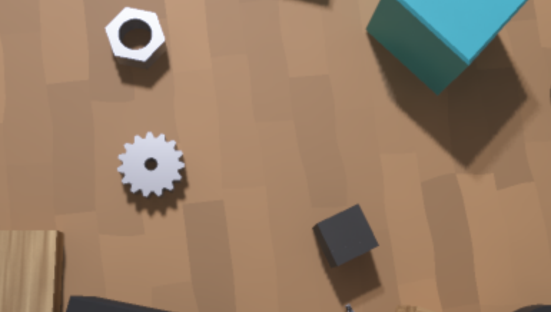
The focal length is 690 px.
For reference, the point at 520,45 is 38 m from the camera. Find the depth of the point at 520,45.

Roughly 38 centimeters. The 38 m figure must have the wrong number or unit.

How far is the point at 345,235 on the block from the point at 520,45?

Approx. 15.3 centimeters

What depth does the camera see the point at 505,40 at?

Approx. 38 centimeters

